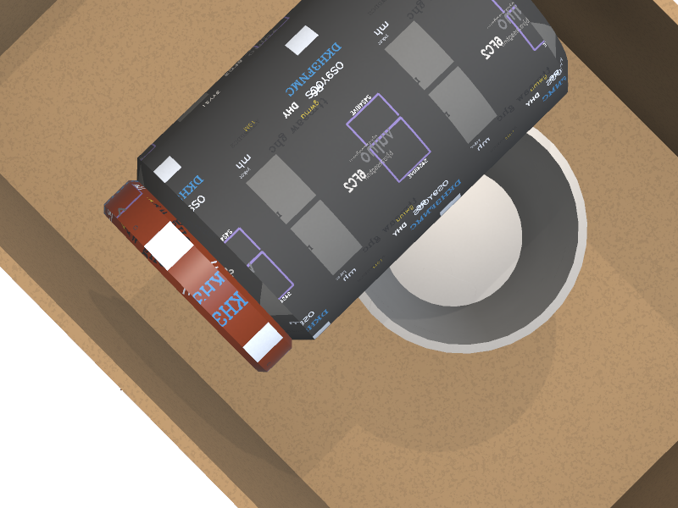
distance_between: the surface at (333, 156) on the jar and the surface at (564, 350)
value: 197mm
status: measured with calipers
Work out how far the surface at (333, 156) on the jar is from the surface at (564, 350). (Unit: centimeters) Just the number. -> 19.7
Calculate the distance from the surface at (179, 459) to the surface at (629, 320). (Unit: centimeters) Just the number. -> 18.2
